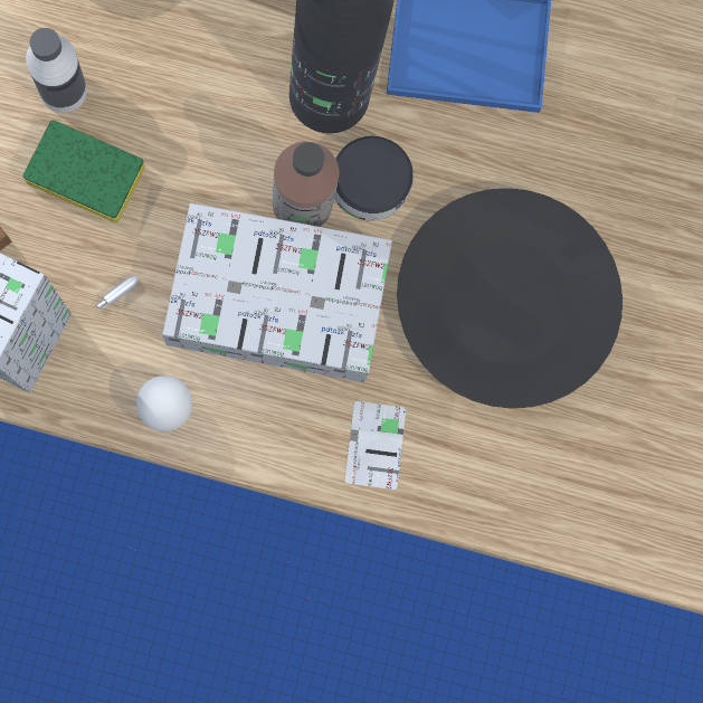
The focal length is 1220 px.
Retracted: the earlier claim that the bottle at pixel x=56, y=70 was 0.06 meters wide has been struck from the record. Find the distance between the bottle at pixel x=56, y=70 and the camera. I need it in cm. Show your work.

True size ≈ 4.9 cm
Opposite edges: (32, 79), (77, 61)
Apparent size = √((77 − 32)² + (79 − 61)²) = 48 px
Distance from the camera = focal length × true size / apparent size = 1220 × 4.9 / 48 = 124.5 cm
